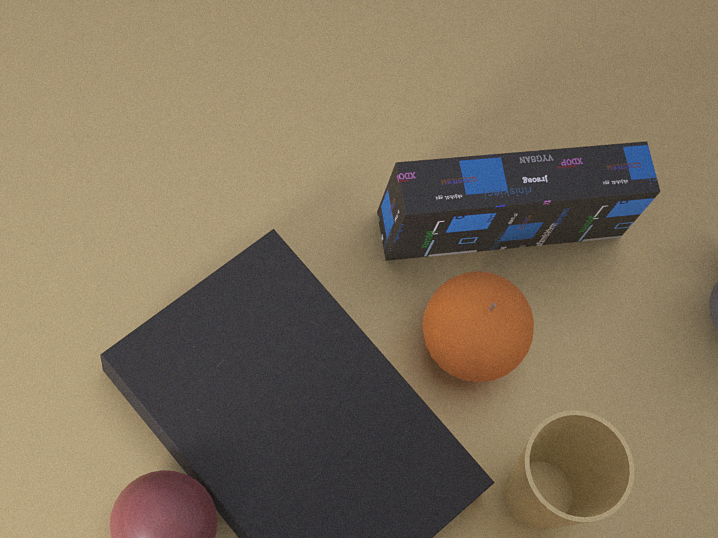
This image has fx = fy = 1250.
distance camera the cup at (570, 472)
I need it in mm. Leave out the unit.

854

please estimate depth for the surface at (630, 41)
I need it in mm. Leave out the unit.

1005

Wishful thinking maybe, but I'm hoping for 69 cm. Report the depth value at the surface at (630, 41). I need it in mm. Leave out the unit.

1005

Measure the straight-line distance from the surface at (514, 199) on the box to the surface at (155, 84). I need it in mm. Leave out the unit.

286

